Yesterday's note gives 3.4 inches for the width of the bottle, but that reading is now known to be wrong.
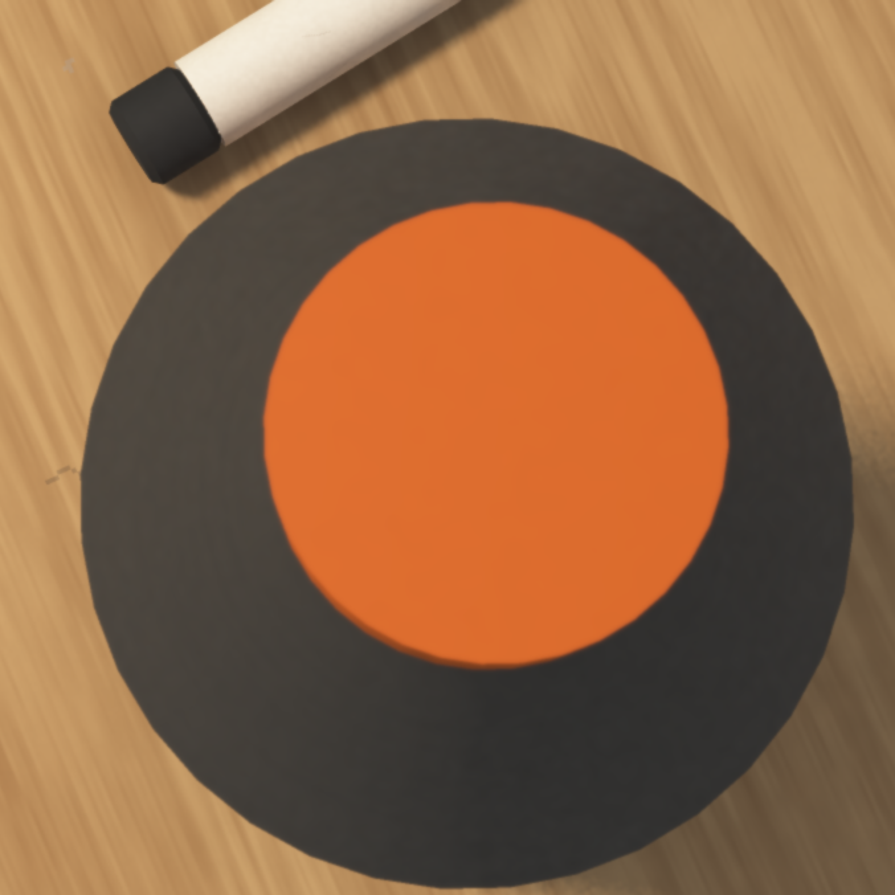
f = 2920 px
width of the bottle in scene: 2.5 inches.
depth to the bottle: 7.4 inches.
